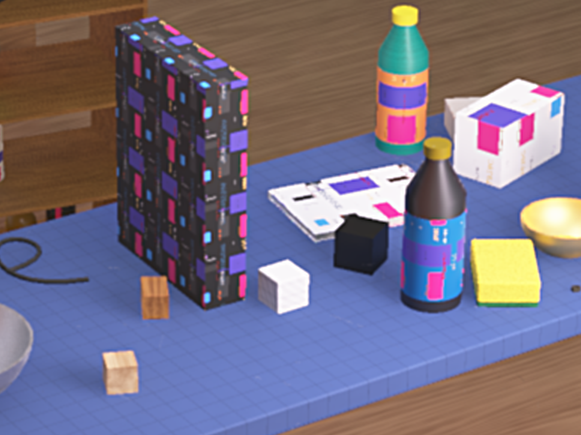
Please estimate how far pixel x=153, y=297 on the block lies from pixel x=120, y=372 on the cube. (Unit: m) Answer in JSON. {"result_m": 0.16}
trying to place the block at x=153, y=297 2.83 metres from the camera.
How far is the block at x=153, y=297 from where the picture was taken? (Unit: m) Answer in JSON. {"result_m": 3.05}
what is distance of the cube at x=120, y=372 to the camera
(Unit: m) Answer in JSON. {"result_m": 2.9}
